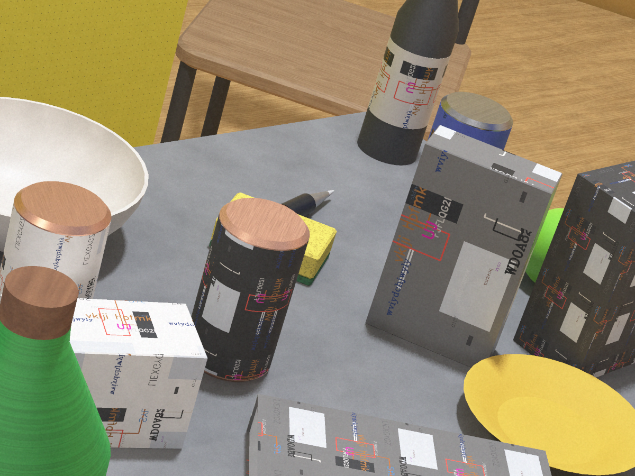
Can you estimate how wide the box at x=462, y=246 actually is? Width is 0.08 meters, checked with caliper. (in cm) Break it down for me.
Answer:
Physical span ≈ 8.0 cm (your figure)
Answer: 8.0 cm
